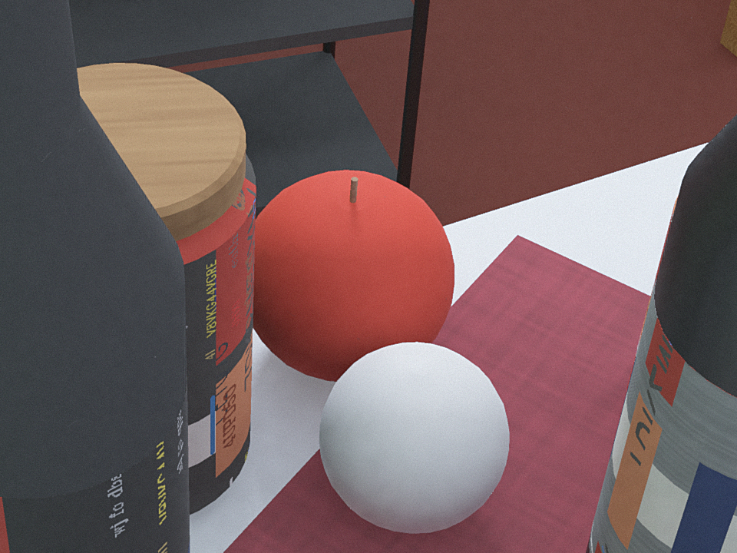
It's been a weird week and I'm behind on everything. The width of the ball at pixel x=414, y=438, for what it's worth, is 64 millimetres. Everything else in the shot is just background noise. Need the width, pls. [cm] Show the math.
Actual span = 6.4 cm (as stated)
No estimate is needed, so the answer is 6.4 cm.
